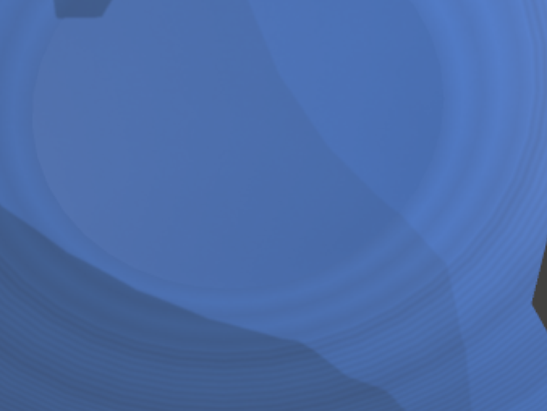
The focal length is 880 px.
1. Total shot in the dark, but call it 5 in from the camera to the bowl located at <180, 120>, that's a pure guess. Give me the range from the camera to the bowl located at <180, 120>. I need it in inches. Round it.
6 in
